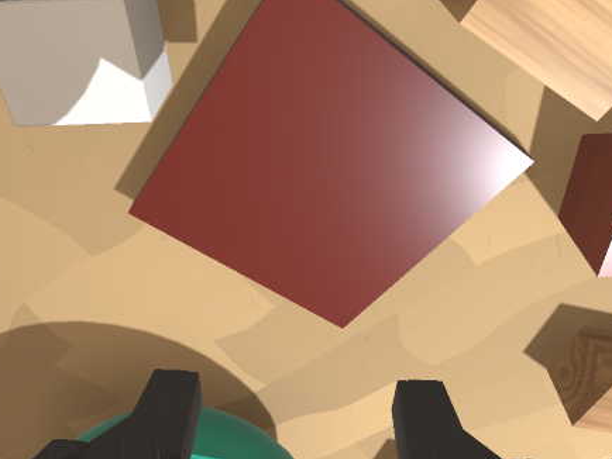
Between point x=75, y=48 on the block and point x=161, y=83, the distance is 0.03 m.
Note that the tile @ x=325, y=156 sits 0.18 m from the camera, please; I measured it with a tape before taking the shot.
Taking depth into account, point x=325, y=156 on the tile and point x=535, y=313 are 0.13 m apart.
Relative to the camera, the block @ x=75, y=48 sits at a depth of 0.14 m.
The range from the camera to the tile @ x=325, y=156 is 0.18 m.
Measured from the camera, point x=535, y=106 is 0.18 m away.
